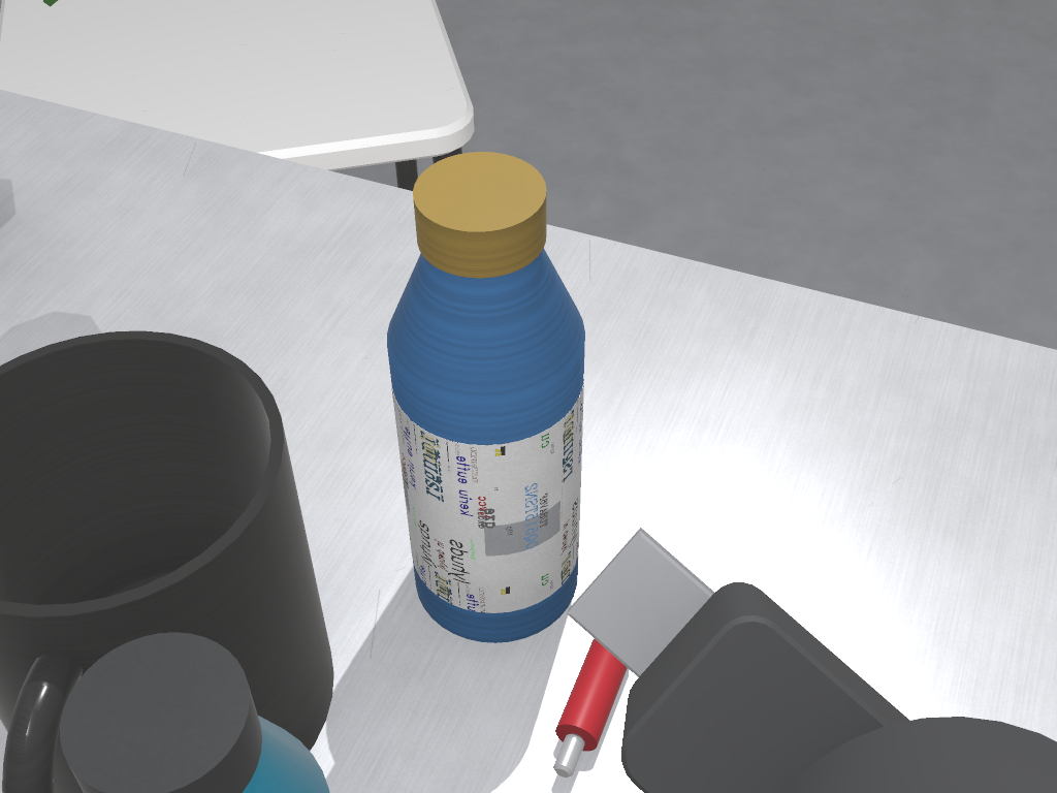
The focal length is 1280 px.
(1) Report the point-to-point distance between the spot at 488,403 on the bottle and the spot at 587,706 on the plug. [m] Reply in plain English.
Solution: ~0.095 metres
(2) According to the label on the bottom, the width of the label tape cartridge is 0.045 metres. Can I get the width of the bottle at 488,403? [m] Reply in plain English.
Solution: About 0.047 metres.
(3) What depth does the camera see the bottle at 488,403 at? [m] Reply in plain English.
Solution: The bottle at 488,403 sits about 0.301 metres away.
